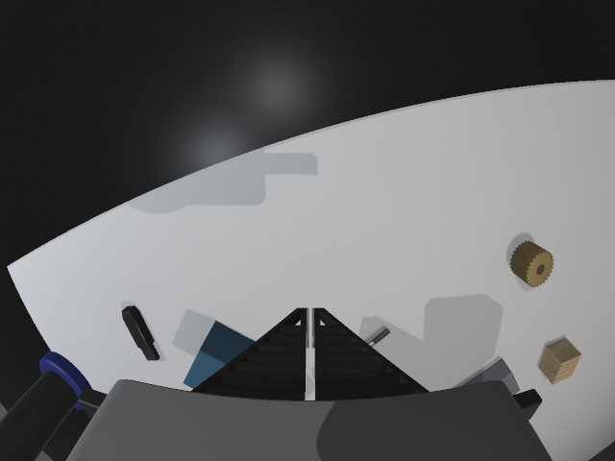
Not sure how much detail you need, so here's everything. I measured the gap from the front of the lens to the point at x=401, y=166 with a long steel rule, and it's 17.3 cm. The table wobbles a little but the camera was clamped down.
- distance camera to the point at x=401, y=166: 17.3 cm
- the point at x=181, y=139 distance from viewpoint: 76.7 cm
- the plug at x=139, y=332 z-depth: 20.9 cm
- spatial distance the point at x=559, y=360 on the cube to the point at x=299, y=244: 27.4 cm
